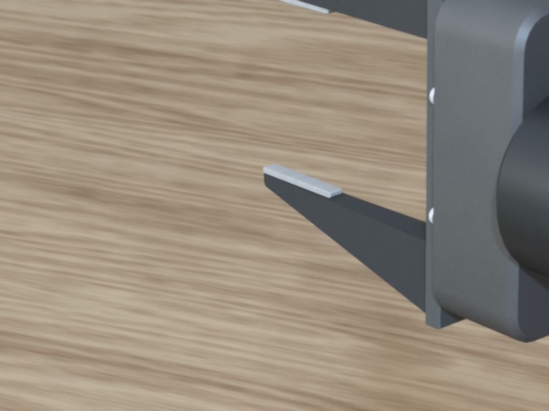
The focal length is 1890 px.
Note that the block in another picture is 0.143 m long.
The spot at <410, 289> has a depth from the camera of 0.539 m.
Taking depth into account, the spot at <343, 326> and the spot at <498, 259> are 1.281 m apart.
